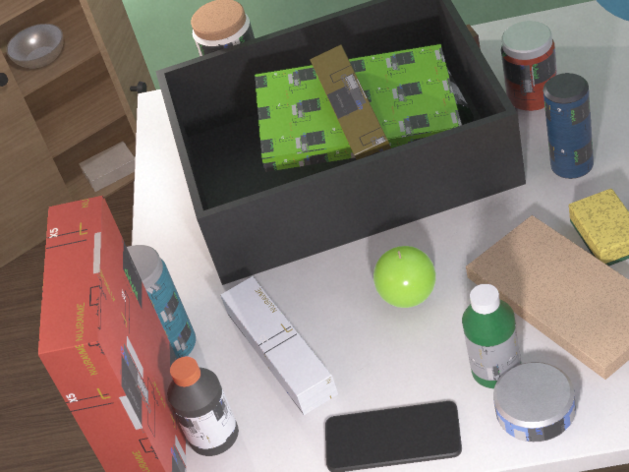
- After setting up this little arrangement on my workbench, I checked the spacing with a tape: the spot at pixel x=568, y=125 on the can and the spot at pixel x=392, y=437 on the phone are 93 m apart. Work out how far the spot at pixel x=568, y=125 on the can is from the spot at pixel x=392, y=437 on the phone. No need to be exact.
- That 93 m doesn't fit this picture. I'd estimate 0.4 m.
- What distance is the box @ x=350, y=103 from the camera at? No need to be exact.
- 1.6 m
